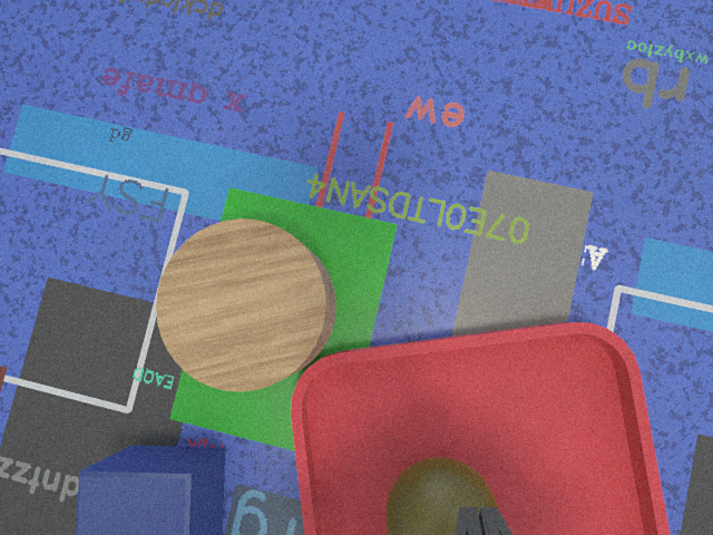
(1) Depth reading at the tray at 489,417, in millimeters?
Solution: approx. 213 mm
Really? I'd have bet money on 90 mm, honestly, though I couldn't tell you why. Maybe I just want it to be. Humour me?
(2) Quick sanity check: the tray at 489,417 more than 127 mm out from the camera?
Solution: yes
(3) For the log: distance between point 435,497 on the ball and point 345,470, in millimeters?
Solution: approx. 48 mm
